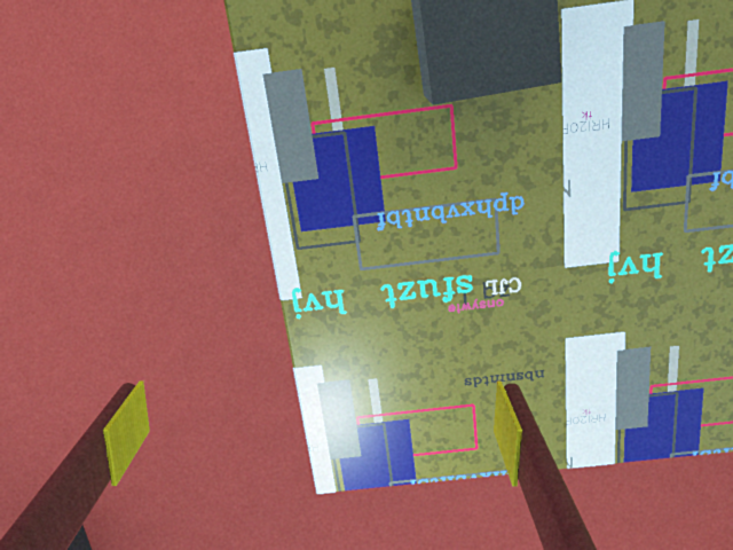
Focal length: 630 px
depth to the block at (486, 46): 35.2 cm.
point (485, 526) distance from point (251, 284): 83.2 cm.
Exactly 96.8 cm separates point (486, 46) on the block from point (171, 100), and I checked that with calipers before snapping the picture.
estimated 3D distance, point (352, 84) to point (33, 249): 111.4 cm.
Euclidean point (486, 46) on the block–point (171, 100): 96.8 cm.
